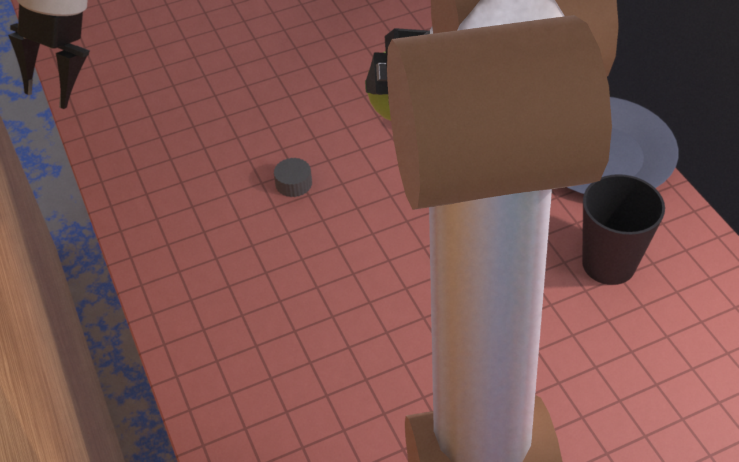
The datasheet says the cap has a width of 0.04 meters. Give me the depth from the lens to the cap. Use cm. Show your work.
Actual size ≈ 4.0 cm (given)
Edges: (275, 179), (311, 175)
Size in pixels = √((311 − 275)² + (179 − 175)²) = 36 px
Focal length ≈ 990 px
Depth = focal length × actual size ÷ size in pixels = 990 × 4.0 ÷ 36 = 110.0 cm
